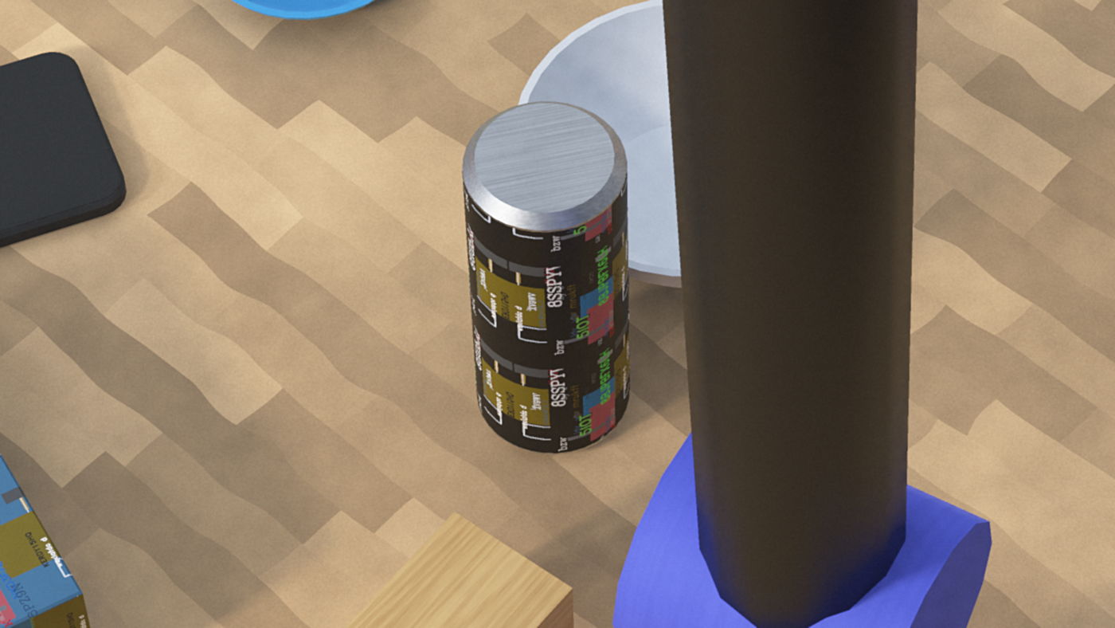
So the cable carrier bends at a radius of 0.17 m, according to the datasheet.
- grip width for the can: 0.05 m
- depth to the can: 1.28 m
